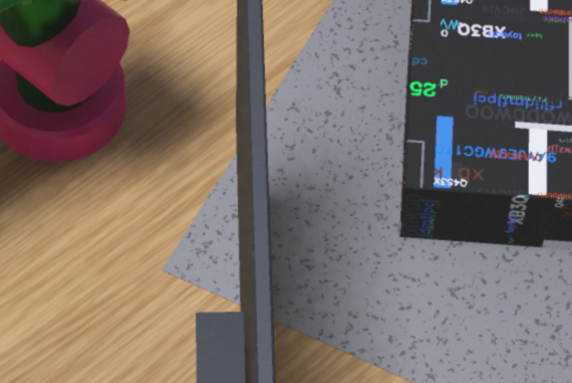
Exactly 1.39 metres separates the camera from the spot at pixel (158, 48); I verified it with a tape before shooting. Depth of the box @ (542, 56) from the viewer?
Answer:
The depth is 1.32 metres.
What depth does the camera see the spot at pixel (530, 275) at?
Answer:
1.3 metres.
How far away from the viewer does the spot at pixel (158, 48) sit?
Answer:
Using the given value, 1.39 metres.
